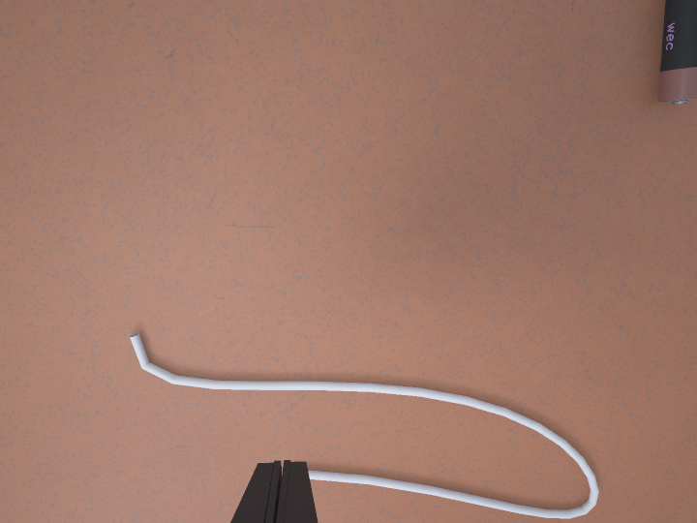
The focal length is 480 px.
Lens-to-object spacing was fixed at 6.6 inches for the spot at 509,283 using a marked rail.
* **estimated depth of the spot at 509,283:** 6.6 inches.
